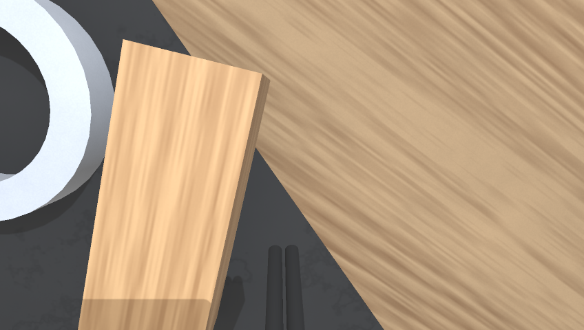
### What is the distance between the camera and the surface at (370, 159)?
roughly 7.8 in

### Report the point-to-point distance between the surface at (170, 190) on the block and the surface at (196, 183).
roughly 0.4 in

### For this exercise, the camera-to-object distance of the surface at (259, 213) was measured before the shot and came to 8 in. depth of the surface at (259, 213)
8 in

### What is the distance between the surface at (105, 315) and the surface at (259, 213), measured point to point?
roughly 3.3 in

